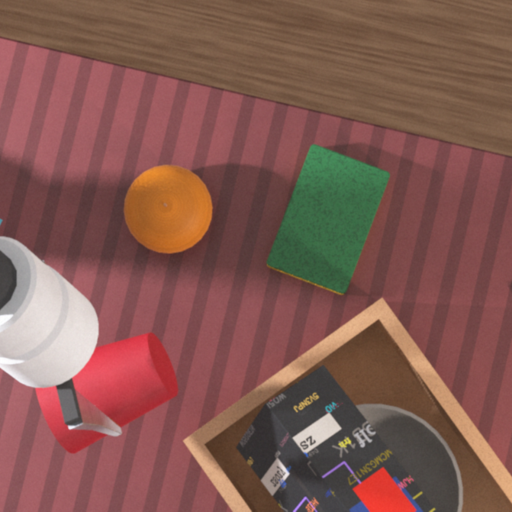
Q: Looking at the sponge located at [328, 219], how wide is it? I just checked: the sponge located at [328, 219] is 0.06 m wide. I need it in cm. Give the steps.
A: Physical span ≈ 6.0 cm (from the question)
So the width is 6.0 cm.
